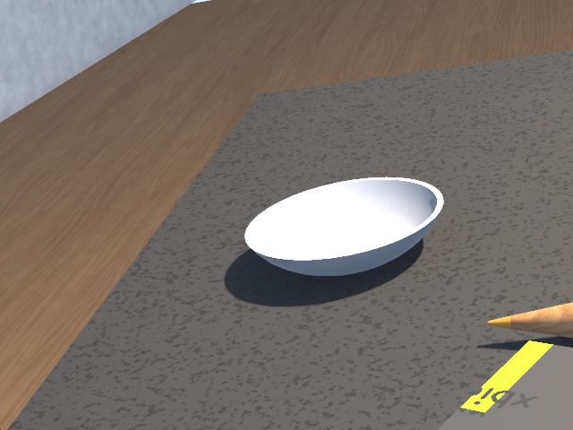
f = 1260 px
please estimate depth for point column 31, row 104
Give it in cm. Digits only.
430
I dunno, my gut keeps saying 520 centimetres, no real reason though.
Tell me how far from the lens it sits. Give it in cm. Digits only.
430
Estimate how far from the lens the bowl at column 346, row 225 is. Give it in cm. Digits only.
62
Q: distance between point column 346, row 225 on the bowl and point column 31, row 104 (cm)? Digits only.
381
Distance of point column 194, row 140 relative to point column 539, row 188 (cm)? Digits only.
292
